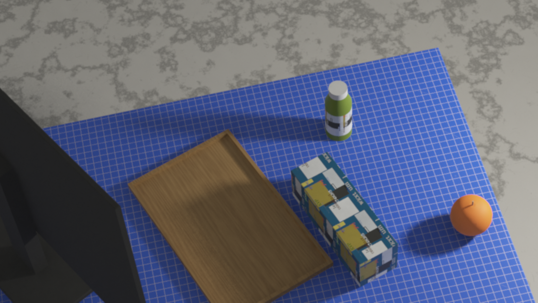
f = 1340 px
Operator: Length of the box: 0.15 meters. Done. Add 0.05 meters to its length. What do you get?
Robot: 0.2 meters.
